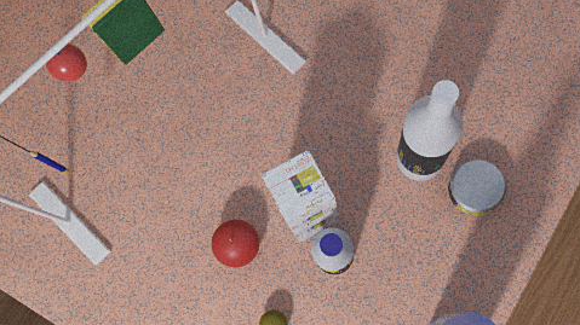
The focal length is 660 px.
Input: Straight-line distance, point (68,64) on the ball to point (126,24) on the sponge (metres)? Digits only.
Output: 0.09
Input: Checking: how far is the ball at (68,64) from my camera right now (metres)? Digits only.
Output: 0.715
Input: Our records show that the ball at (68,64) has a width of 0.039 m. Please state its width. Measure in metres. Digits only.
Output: 0.039
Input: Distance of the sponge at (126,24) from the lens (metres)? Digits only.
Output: 0.766
